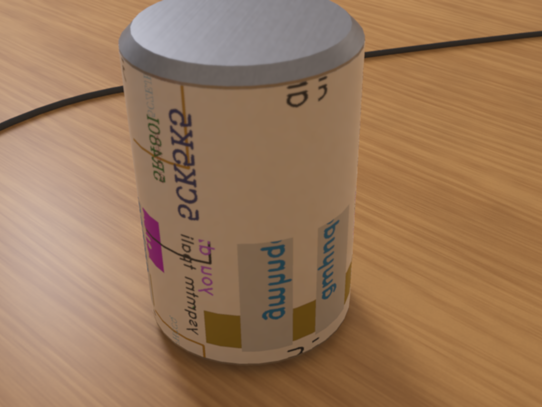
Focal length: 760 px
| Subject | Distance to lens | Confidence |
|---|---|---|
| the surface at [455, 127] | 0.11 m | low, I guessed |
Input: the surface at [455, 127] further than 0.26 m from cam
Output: yes
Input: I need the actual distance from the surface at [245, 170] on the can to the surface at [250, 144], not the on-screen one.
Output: about 0.008 m
